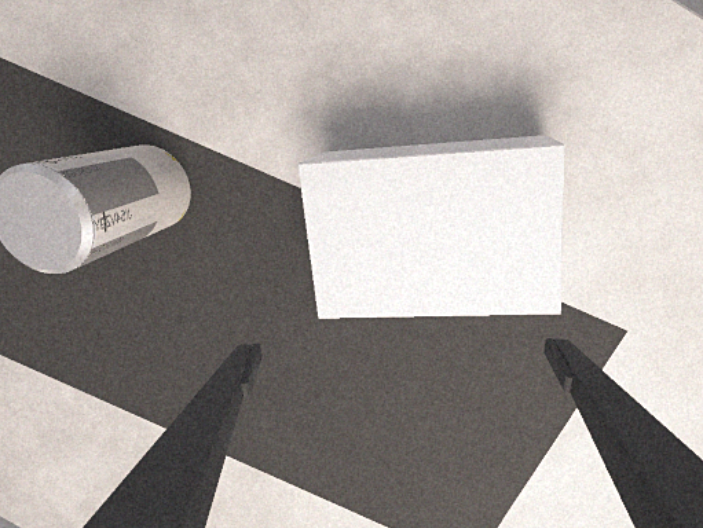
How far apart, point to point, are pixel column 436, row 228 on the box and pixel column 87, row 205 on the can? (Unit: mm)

That's roughly 203 mm.

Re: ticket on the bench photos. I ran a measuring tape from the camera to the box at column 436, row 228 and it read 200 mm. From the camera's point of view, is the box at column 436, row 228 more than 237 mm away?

no

